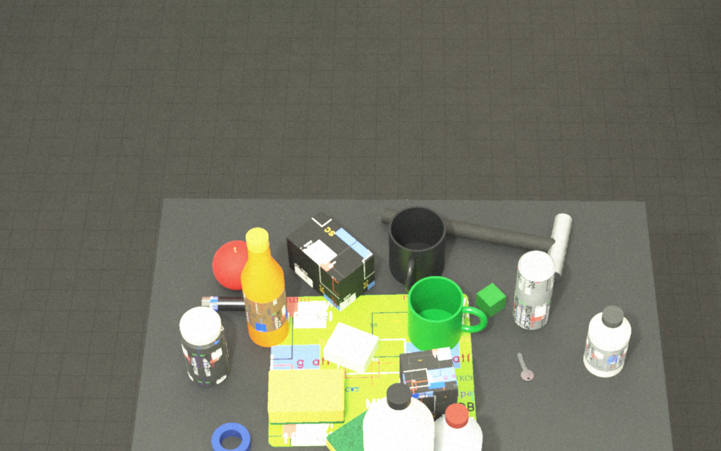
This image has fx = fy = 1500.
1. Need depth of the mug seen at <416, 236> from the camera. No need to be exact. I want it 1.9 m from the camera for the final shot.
About 2.3 m.
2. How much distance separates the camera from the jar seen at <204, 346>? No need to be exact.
About 2.1 m.
